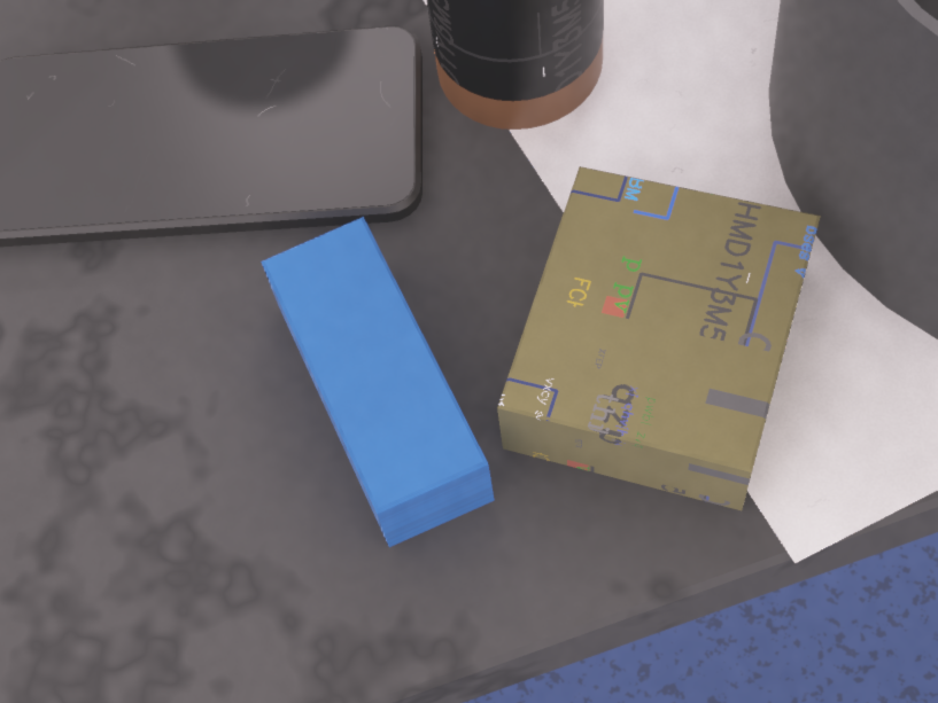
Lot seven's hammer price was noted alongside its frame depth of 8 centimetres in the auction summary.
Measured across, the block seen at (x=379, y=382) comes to 3 centimetres.
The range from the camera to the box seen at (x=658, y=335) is 40 centimetres.
